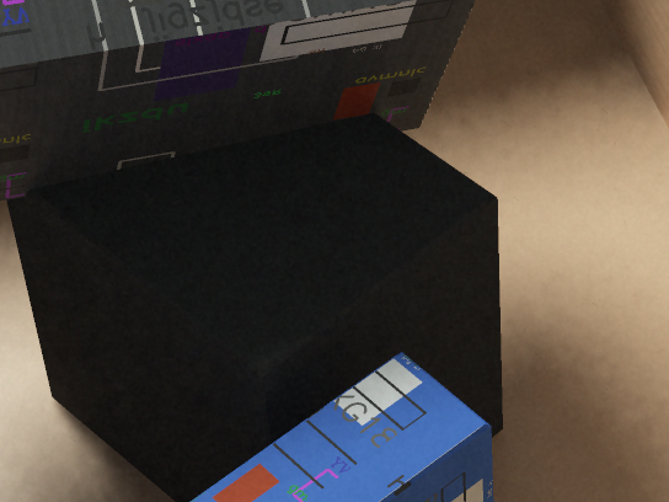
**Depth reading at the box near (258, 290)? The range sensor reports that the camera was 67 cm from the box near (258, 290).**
The depth of the box near (258, 290) is 67 cm.

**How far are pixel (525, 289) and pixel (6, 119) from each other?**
The vector from pixel (525, 289) to pixel (6, 119) has a length of 20.5 cm.

